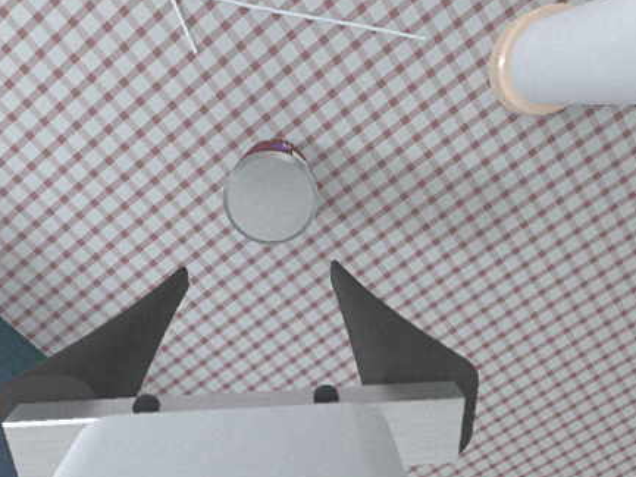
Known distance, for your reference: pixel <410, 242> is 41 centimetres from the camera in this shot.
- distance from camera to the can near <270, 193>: 25.6 centimetres.
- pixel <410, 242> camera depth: 41 centimetres.
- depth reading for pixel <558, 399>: 49.4 centimetres.
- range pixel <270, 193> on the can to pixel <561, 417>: 48.4 centimetres.
